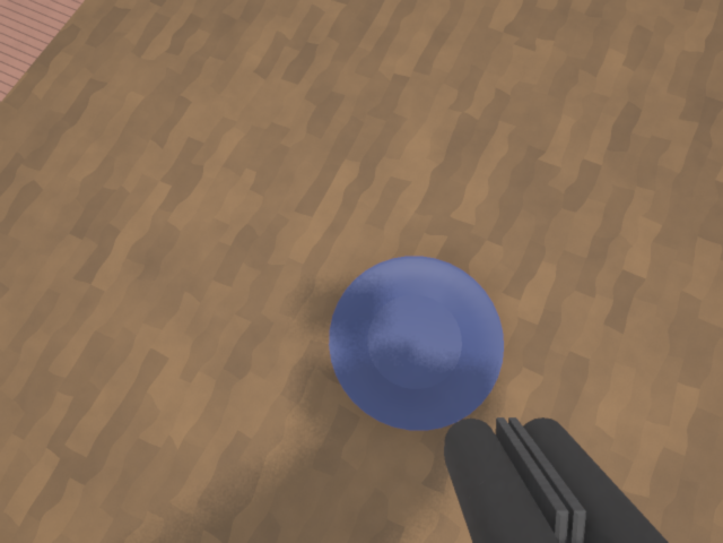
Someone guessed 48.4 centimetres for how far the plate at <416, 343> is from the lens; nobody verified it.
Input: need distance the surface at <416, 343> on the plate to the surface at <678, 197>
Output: 27.6 centimetres
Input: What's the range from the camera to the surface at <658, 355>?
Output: 36.6 centimetres
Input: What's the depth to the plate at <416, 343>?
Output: 37.4 centimetres
